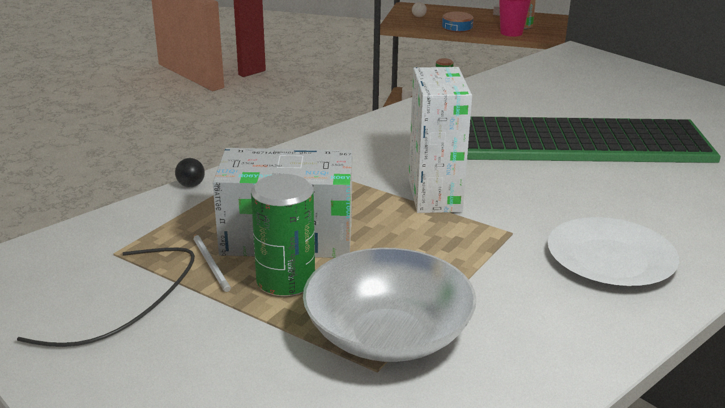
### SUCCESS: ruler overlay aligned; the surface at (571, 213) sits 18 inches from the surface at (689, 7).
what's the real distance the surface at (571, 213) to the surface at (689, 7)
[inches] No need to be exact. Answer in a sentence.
In the real scene, the surface at (571, 213) and the surface at (689, 7) are separated by 18 inches, point to point.

